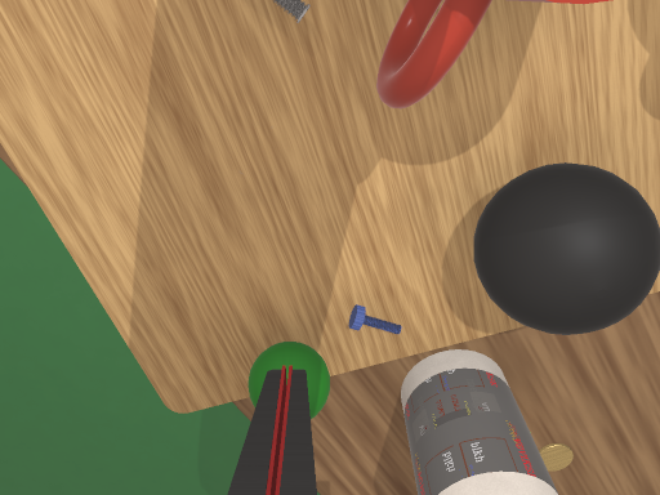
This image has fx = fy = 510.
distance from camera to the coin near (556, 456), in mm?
300 mm
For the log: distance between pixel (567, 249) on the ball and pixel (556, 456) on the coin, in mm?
187 mm
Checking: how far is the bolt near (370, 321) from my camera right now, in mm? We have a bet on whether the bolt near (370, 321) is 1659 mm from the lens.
247 mm
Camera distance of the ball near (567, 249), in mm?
170 mm
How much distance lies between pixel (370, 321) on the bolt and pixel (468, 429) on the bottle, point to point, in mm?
65 mm
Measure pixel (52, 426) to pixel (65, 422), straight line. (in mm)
41 mm
